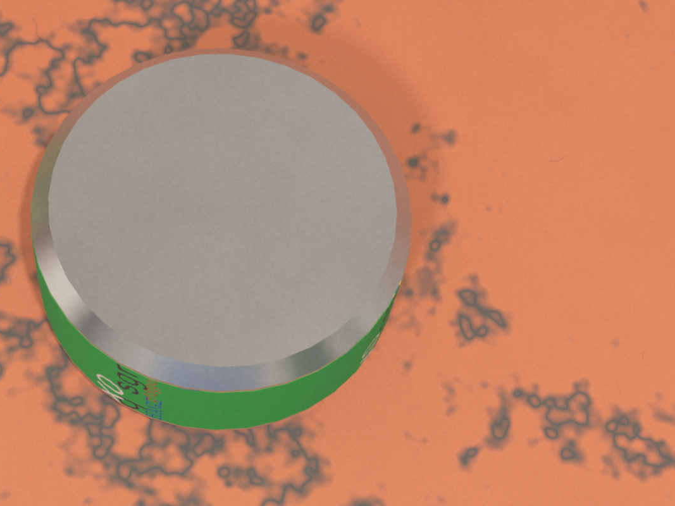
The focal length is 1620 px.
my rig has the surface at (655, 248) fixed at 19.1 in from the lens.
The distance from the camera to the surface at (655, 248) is 19.1 in.
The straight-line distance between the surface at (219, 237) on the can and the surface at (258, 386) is 1.6 in.
